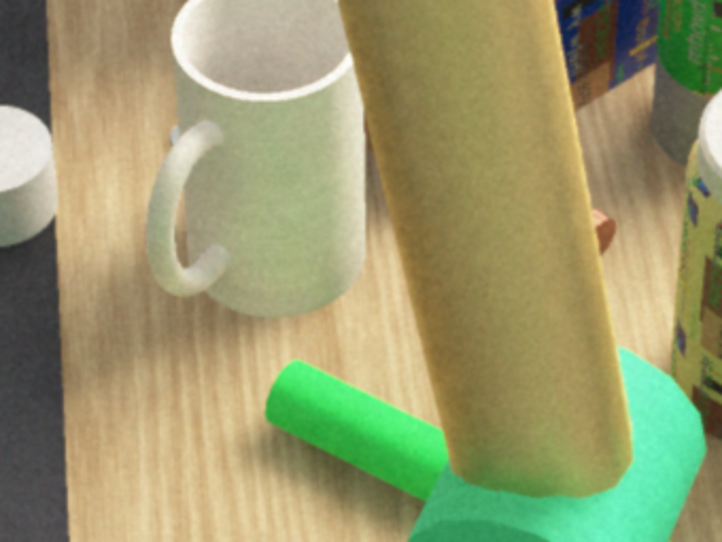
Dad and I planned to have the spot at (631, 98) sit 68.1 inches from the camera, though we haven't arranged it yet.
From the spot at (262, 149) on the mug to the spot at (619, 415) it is 10.1 inches.
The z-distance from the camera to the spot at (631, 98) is 49 inches.
